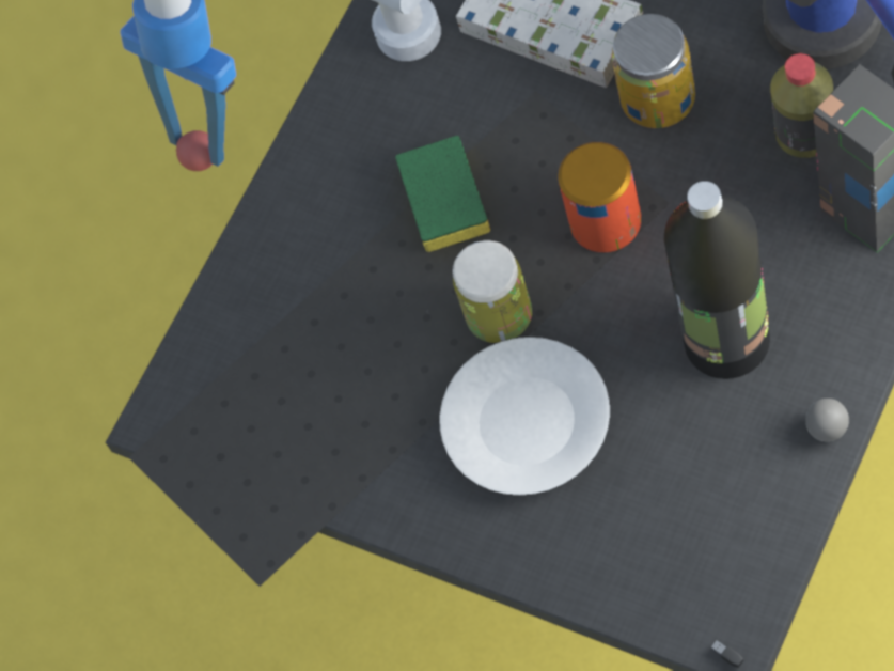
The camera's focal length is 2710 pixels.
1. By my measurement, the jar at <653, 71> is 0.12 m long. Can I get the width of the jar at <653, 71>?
0.07 m
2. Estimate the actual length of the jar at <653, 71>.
0.12 m
